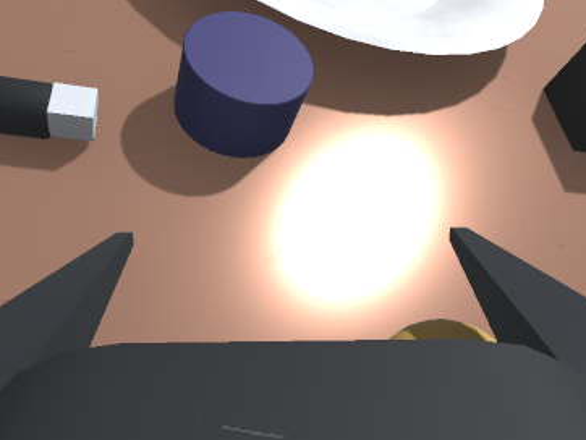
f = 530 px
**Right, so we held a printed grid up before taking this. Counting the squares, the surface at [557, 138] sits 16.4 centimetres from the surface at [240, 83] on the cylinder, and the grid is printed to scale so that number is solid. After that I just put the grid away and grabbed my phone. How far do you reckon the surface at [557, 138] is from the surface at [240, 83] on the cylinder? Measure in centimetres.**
16.4 centimetres

